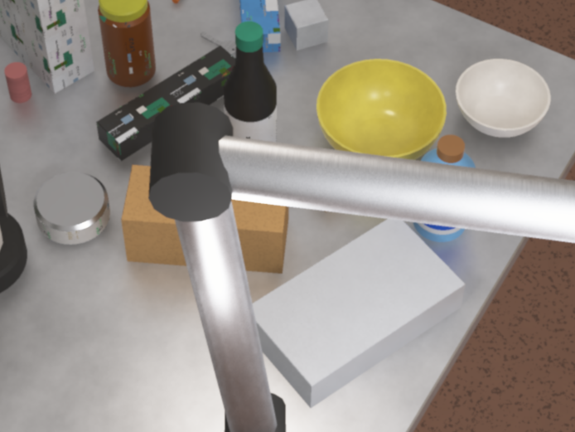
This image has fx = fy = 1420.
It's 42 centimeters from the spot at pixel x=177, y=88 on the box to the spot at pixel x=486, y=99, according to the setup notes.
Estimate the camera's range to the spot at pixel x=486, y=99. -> The camera is 193.3 centimeters from the spot at pixel x=486, y=99.
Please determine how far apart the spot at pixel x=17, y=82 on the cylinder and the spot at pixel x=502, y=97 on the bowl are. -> It comes to 65.4 centimeters.
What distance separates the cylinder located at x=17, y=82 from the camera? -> Depth: 189.6 centimeters.
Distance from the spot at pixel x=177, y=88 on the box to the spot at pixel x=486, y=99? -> 42 centimeters
